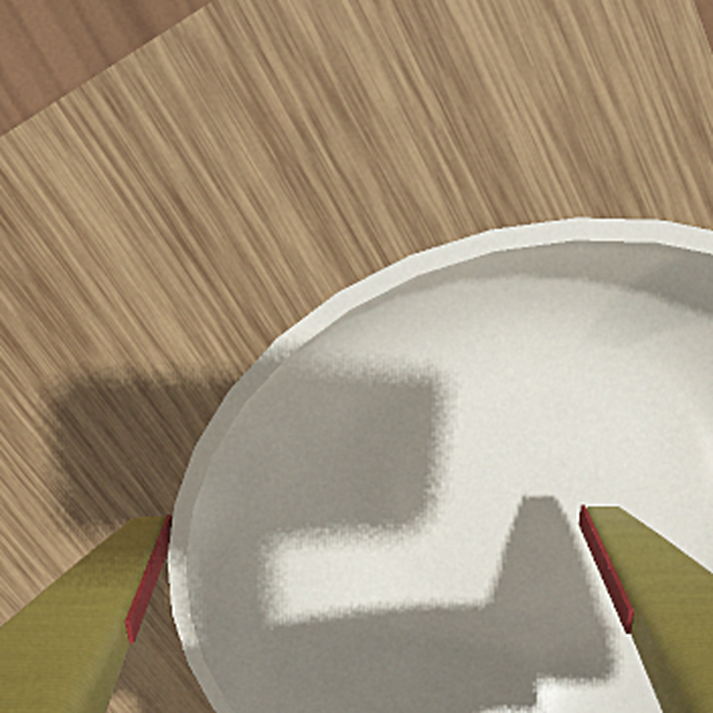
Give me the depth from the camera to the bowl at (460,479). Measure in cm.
Roughly 15.6 centimeters
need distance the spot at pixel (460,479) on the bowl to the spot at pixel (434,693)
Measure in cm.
Roughly 5 centimeters
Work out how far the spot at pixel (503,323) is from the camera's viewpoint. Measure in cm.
Roughly 13.9 centimeters
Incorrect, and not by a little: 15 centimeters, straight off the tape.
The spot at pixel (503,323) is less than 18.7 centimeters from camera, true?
Yes
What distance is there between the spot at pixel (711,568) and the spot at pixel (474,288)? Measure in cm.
Roughly 8.7 centimeters
